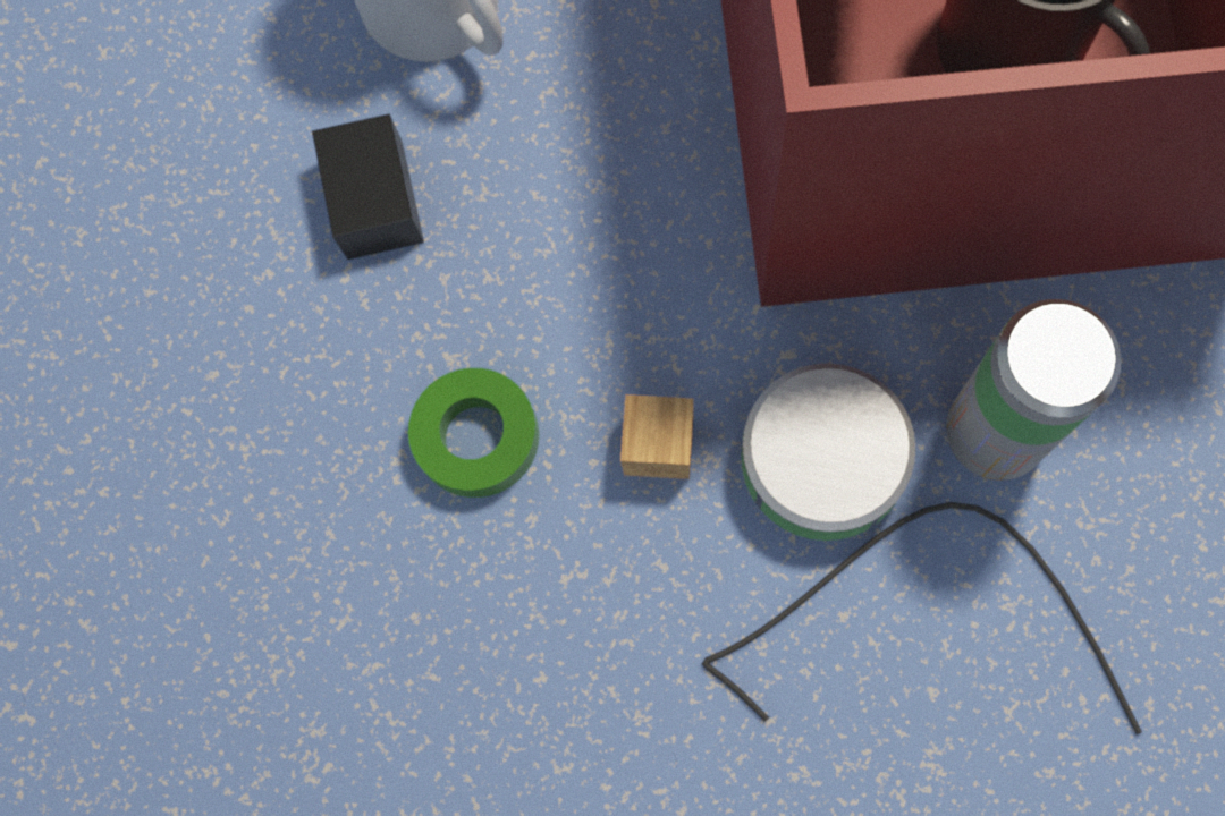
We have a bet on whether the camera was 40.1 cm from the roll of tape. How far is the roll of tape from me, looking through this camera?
The roll of tape sits about 69.7 cm away.
